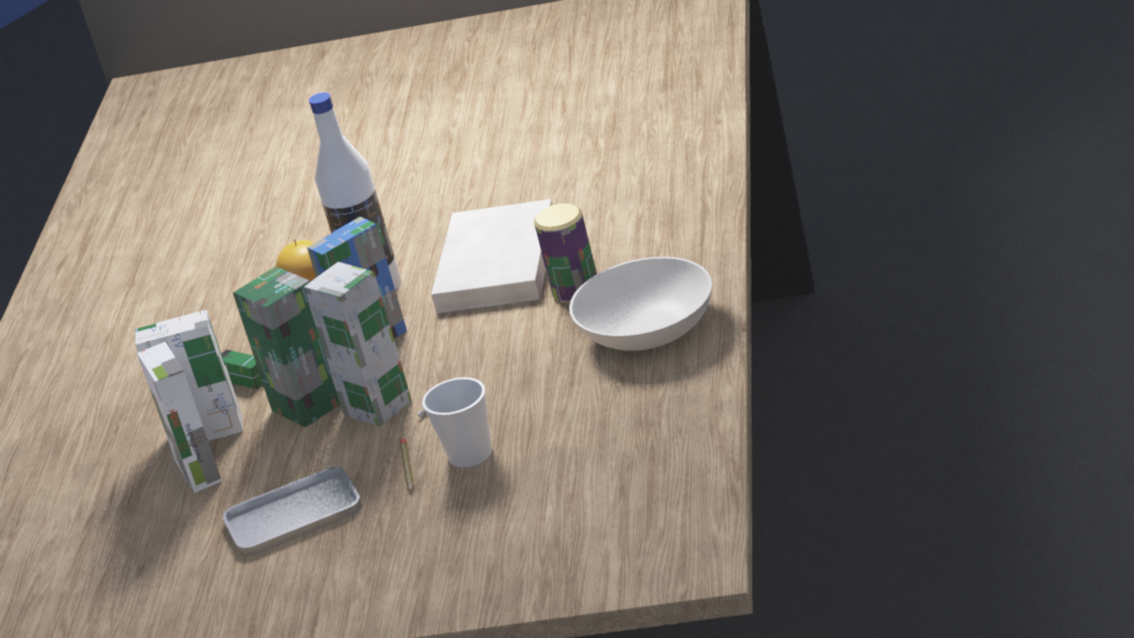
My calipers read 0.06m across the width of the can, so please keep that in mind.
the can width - 0.06m
